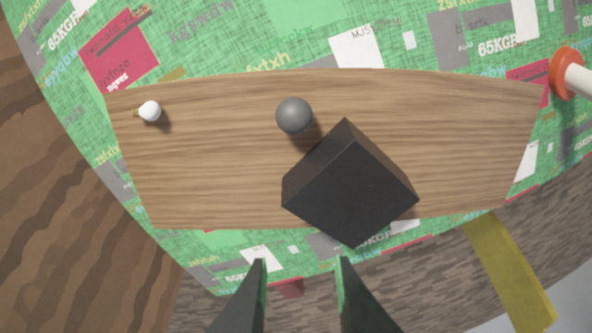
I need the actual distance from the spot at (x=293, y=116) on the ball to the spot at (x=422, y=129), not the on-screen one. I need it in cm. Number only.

18.1

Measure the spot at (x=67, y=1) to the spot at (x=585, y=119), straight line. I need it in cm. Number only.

89.3

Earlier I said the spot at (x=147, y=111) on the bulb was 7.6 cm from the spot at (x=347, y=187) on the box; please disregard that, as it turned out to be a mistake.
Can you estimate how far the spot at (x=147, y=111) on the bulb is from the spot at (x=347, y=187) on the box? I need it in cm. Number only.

25.4

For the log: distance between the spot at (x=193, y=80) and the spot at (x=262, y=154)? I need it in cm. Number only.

12.9

